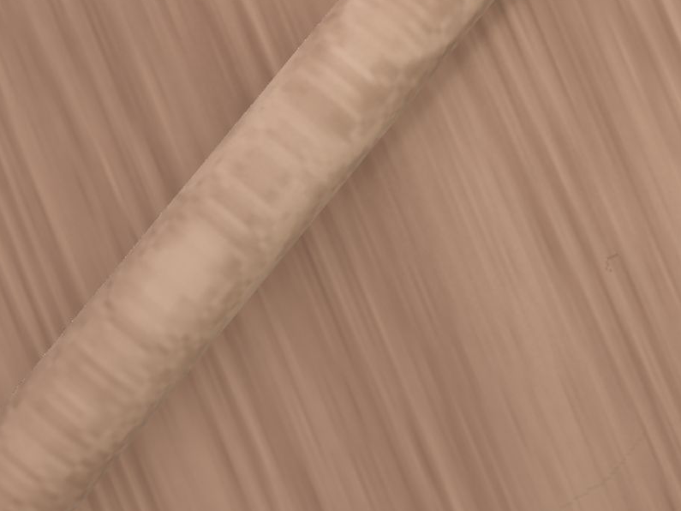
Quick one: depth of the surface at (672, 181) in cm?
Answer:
About 25.1 cm.
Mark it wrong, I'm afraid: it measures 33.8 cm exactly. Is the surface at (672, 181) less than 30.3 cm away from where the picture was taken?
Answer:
No.
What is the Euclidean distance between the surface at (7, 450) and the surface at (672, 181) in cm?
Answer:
About 20.1 cm.
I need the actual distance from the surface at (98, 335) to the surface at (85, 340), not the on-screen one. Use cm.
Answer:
About 0.4 cm.
